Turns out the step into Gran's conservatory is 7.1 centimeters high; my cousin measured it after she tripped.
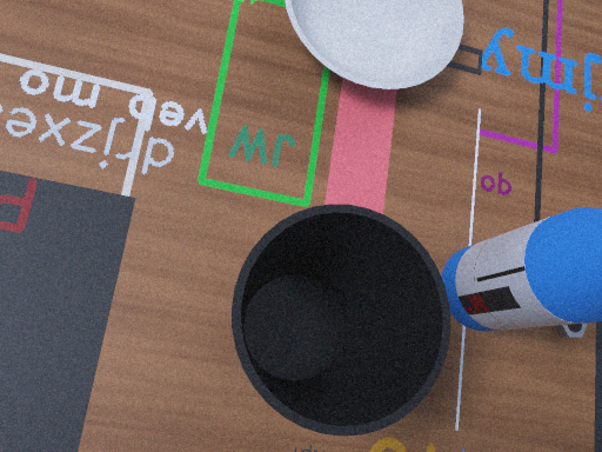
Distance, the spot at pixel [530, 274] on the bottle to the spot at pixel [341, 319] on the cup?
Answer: 8.6 centimeters
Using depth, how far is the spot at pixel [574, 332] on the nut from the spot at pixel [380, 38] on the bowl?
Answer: 18 centimeters
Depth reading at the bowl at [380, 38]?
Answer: 30.1 centimeters
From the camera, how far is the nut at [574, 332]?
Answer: 29 centimeters
